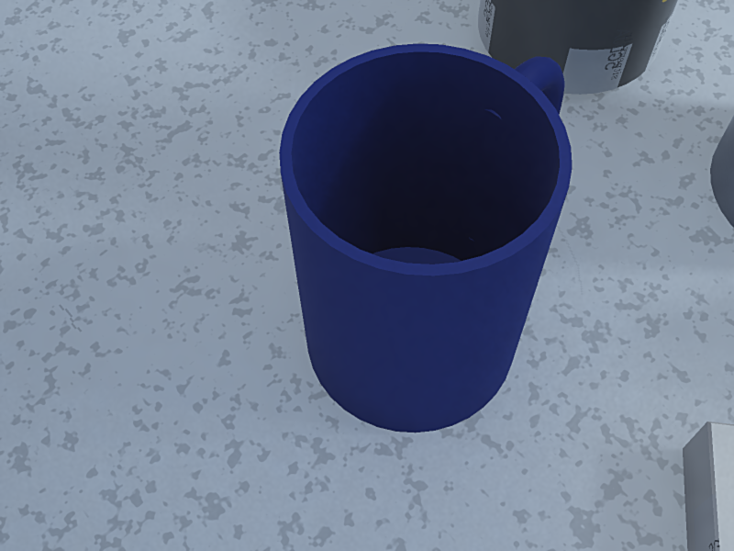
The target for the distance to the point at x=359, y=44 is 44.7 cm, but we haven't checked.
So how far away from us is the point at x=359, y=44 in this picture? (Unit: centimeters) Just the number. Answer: 37.1
